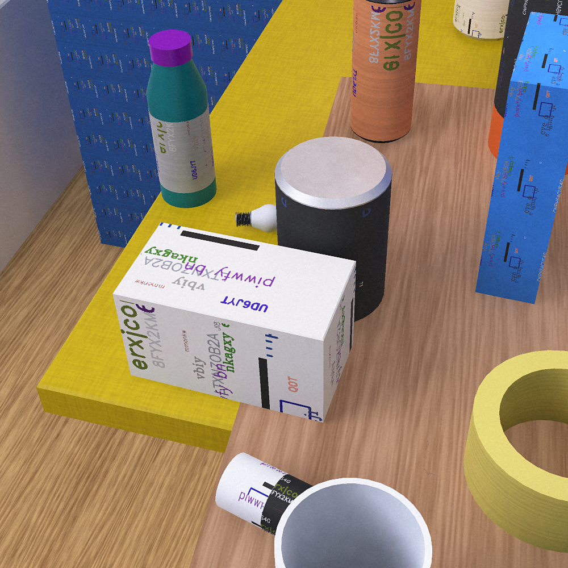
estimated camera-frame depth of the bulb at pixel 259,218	26 in
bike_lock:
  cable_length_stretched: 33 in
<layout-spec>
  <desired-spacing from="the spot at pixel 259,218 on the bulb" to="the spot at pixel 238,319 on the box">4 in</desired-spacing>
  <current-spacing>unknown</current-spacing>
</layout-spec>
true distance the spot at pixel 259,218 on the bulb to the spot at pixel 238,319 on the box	7 in
